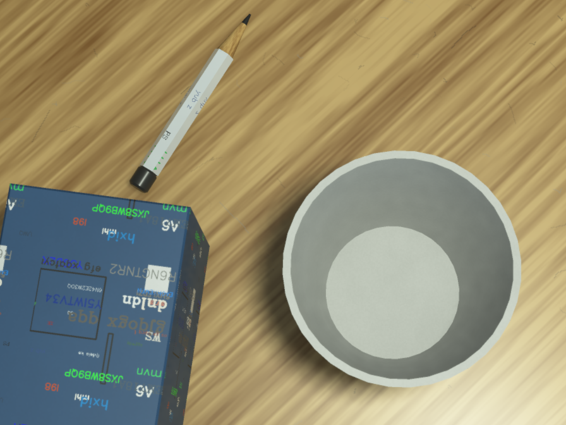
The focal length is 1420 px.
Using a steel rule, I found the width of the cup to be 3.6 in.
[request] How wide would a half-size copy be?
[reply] It works out to 1.8 in.
